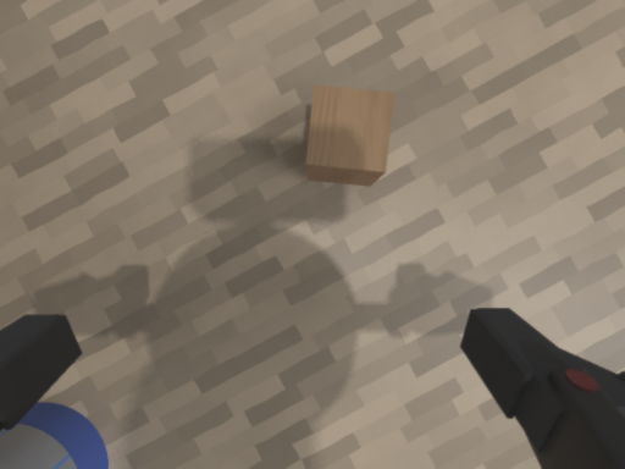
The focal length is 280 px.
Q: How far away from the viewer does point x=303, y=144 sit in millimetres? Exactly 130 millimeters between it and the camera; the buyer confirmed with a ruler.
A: 130
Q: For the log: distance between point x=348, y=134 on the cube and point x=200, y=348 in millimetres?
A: 115
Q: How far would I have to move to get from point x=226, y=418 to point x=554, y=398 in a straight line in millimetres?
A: 128
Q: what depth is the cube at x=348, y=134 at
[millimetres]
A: 101
